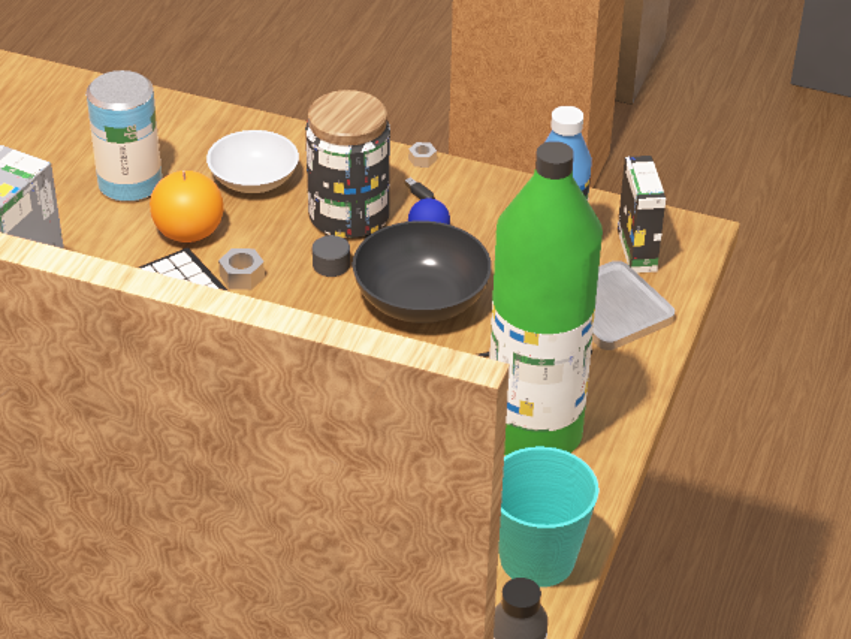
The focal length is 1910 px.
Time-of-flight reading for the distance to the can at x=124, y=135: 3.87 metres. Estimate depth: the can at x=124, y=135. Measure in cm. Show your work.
Distance = 387.0 cm (from the question)
So the depth is 387.0 cm.
